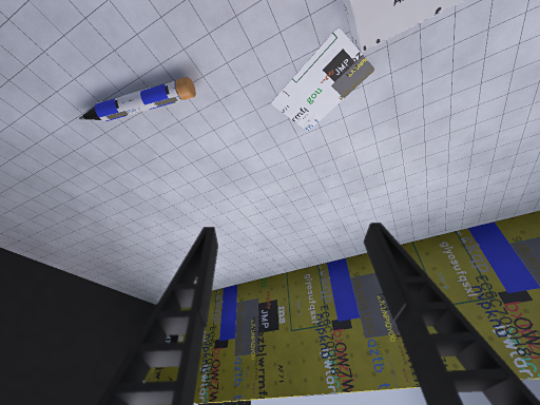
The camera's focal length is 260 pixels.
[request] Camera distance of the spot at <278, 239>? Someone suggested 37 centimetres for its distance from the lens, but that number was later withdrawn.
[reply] 46.6 centimetres
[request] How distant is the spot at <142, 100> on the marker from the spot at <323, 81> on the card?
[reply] 16.7 centimetres
